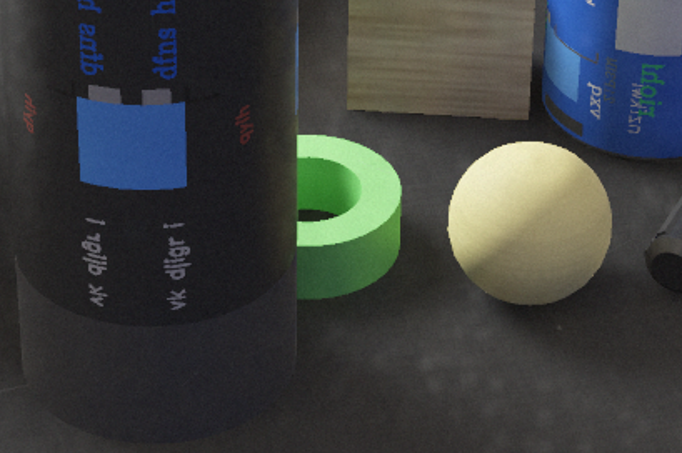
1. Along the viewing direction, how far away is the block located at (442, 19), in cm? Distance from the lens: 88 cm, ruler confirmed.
88 cm
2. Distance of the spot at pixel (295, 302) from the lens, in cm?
About 79.3 cm
